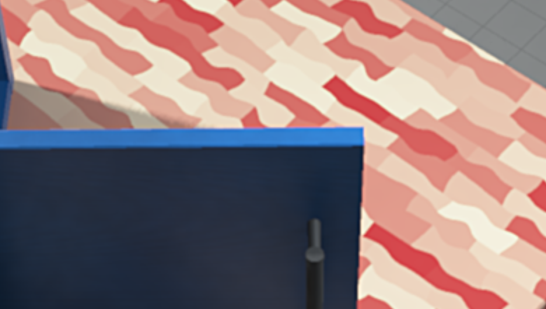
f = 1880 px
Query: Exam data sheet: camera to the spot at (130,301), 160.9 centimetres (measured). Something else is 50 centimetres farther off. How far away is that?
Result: 210.9 centimetres
